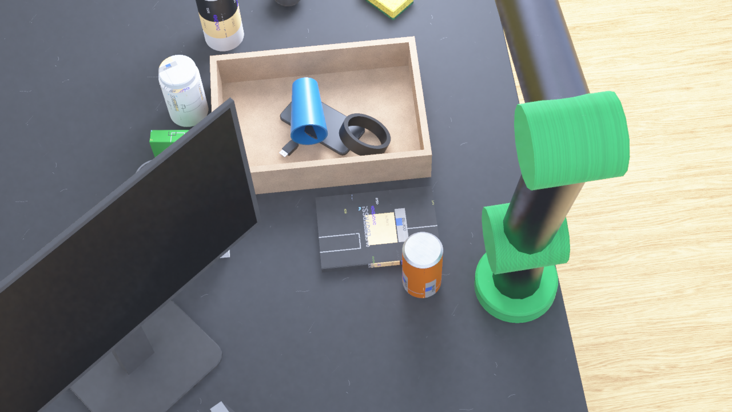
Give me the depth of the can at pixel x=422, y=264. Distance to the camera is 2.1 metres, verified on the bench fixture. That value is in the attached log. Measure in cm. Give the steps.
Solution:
Depth = 210.0 cm (your figure)
Answer: 210.0 cm
